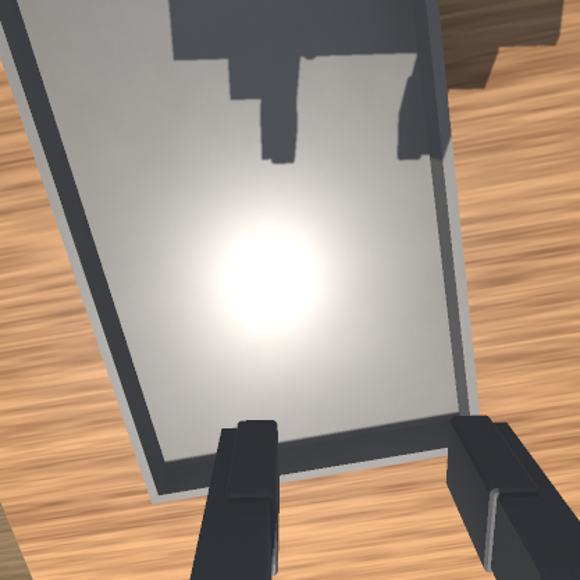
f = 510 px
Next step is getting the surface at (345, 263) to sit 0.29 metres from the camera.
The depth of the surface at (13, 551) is 1.294 metres.
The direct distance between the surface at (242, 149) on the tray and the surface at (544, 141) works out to 0.133 metres.
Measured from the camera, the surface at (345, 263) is 0.237 metres away.
